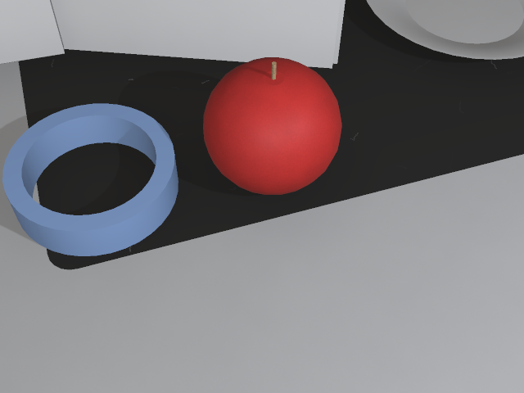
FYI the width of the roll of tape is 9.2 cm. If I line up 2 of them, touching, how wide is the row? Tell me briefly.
That would be 18.4 cm.
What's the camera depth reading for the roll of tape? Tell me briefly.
The camera is 40.7 cm from the roll of tape.
